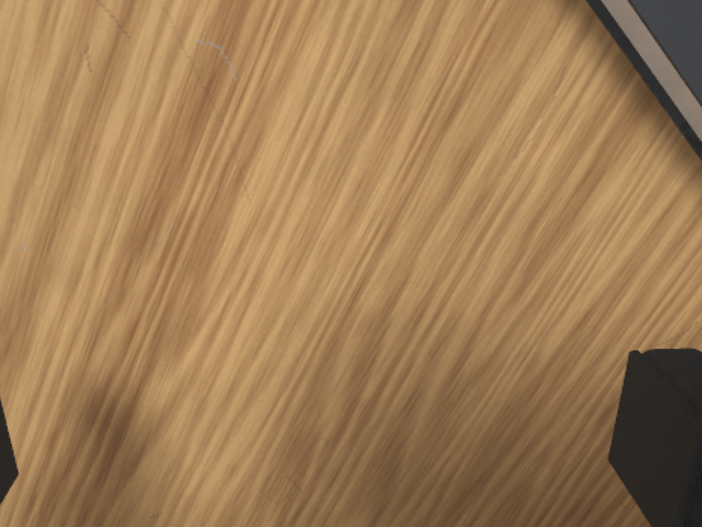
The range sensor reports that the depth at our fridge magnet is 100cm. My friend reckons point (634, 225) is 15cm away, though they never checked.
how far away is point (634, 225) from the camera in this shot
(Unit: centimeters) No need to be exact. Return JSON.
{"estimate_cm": 12}
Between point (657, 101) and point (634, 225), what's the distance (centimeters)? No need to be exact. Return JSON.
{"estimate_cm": 2}
